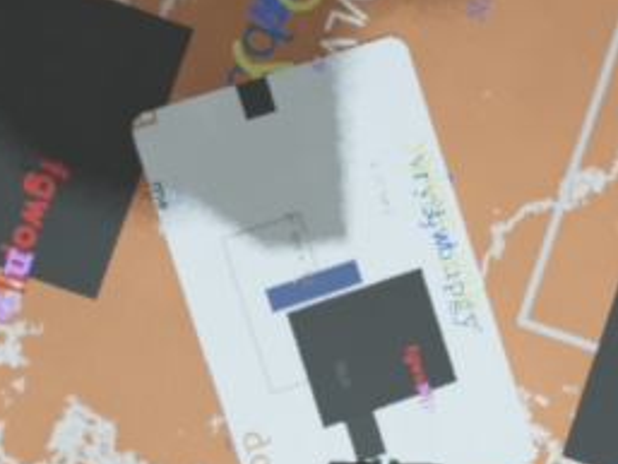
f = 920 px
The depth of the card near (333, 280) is 17 cm.
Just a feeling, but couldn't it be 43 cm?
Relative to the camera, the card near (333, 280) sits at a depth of 17 cm.
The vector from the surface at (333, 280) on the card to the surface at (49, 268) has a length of 5 cm.
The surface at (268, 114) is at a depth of 17 cm.
